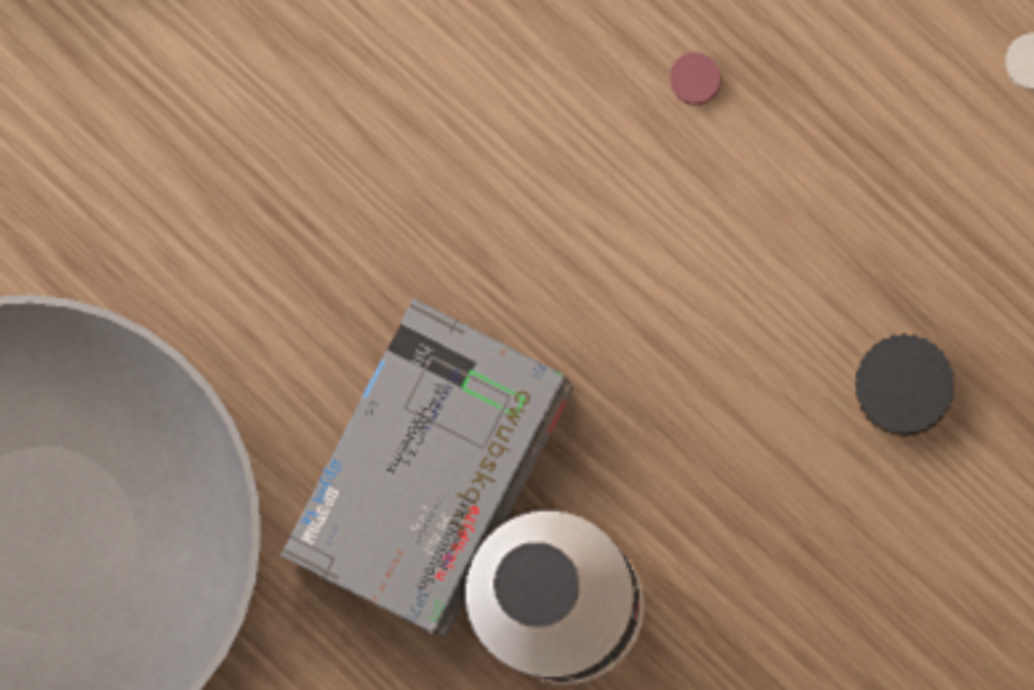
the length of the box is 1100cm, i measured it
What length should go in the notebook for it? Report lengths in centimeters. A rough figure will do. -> Roughly 11cm. The 1100cm figure must have the wrong number or unit.
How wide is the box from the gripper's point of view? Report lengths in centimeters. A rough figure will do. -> 7cm
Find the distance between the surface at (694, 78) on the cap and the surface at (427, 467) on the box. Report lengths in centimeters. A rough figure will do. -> 19cm
